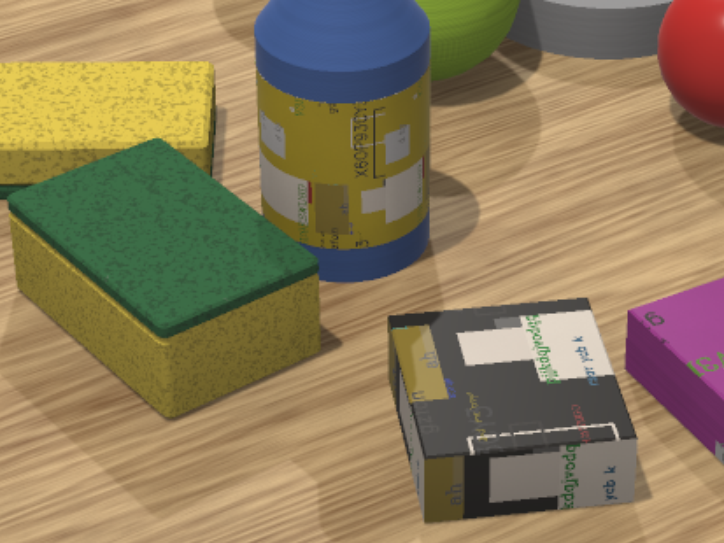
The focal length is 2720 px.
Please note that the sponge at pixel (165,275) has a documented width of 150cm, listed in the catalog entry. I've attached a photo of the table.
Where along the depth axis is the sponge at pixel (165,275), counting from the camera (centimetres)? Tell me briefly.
About 93.3cm from the camera.
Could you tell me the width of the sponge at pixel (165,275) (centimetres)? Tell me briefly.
It looks closer to 7.5cm, so I'd double-check that 150cm.
